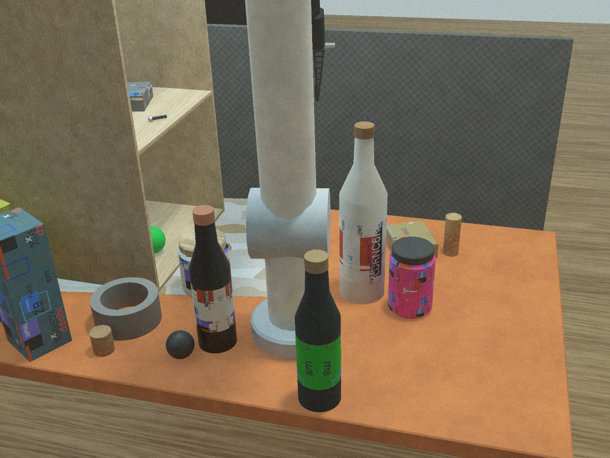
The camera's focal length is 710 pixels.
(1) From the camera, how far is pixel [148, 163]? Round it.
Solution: about 58 inches
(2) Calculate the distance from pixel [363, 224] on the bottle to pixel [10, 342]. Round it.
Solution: about 23 inches
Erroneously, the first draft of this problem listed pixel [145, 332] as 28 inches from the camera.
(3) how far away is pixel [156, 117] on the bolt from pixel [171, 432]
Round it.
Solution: about 35 inches
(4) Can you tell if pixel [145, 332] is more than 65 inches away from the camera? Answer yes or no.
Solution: no
